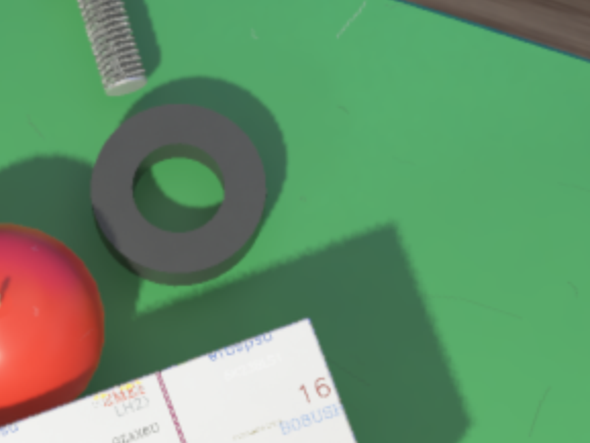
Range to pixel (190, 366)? 1.67 m
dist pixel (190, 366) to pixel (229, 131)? 0.11 m
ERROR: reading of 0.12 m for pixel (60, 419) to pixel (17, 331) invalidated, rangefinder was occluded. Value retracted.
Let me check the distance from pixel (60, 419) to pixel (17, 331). 0.04 m
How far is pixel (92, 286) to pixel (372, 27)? 0.15 m
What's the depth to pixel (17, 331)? 1.68 m
